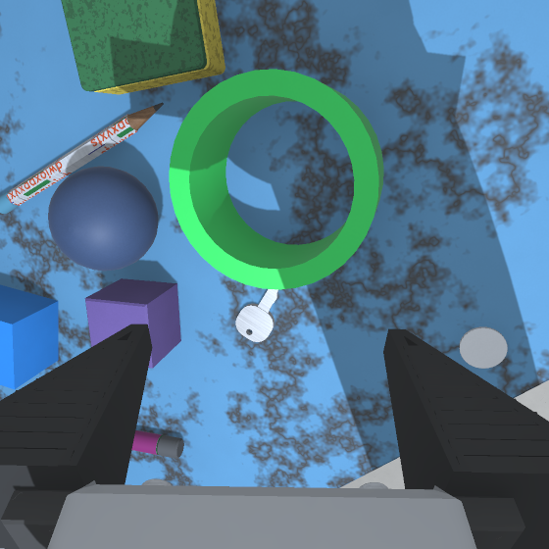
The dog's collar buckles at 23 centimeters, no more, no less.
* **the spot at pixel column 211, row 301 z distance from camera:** 28.8 centimeters
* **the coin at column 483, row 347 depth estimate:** 25.1 centimeters
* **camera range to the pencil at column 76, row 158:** 27.2 centimeters
